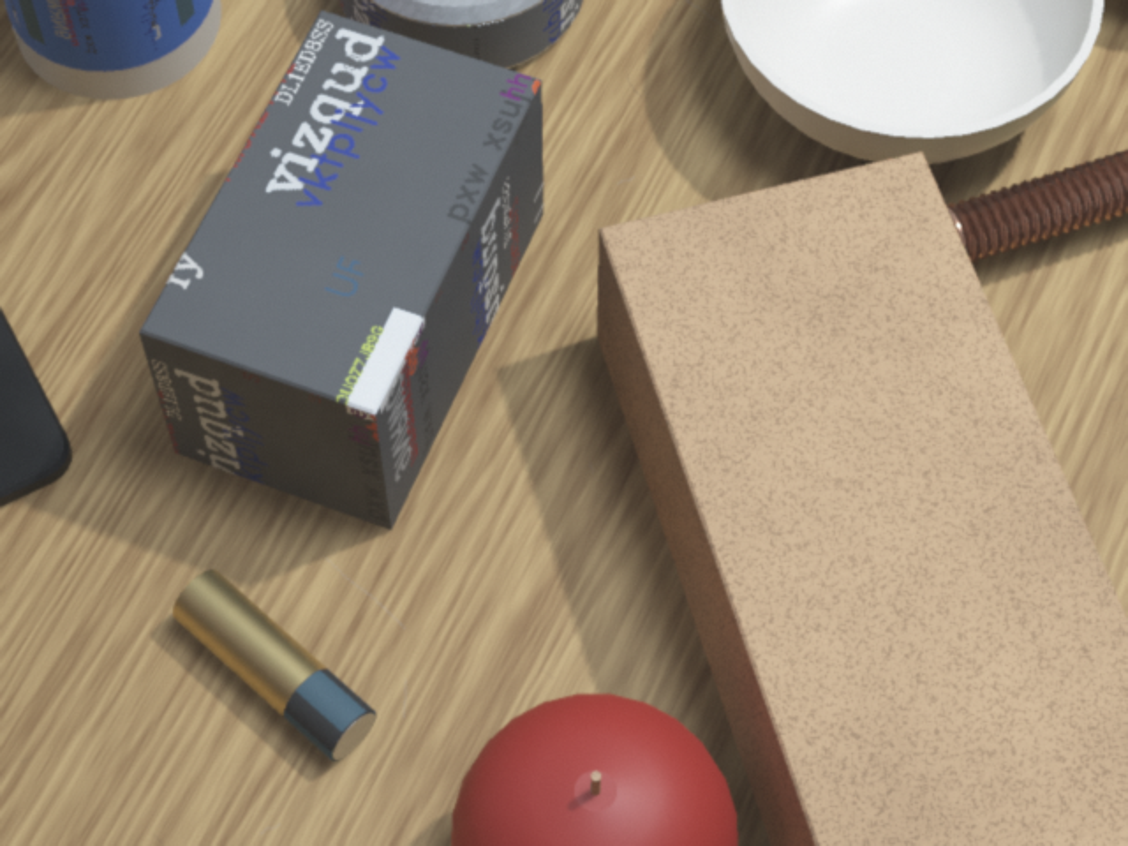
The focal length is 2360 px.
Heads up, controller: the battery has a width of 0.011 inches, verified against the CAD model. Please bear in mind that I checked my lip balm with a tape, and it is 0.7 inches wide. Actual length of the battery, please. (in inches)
roughly 2.6 inches
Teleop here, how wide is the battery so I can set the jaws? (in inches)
It looks closer to 0.7 inches, so I'd double-check that 0.011 inches.
